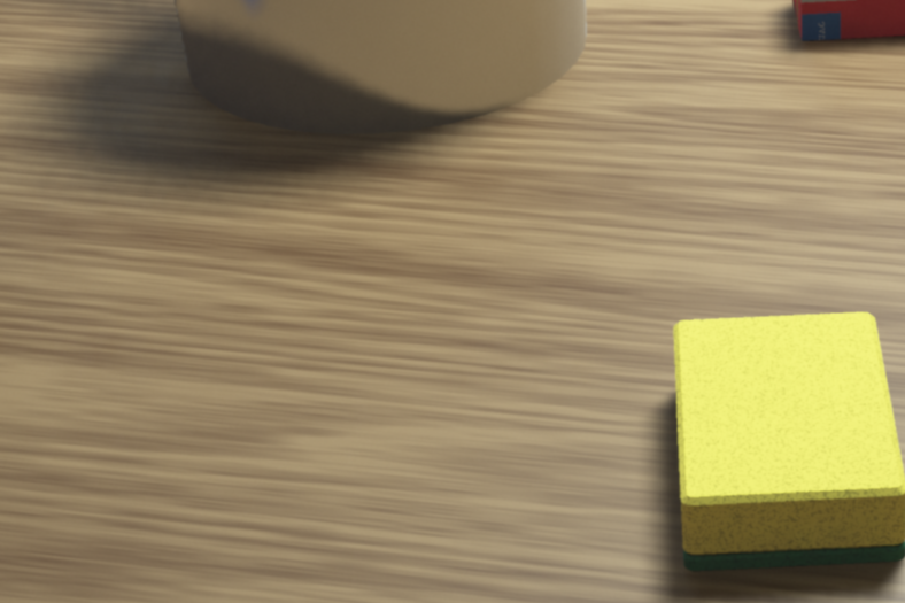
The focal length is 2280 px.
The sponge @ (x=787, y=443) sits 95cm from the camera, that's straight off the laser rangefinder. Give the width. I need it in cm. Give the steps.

Depth ≈ 95.0 cm (your figure)
Edge pixels: (679, 446), (896, 436)
Apparent size = √((896 − 679)² + (446 − 436)²) = 217 px
Actual size = depth × apparent size / focal length = 95.0 × 217 / 2280 = 9.0 cm
